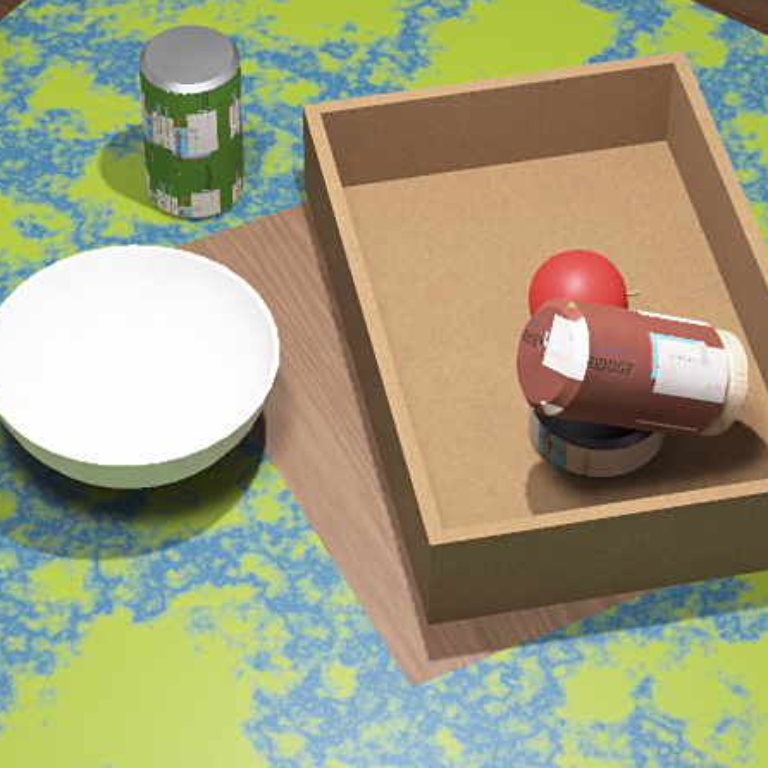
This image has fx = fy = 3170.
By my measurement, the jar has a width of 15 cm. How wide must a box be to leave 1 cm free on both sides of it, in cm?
That would be 17 cm.

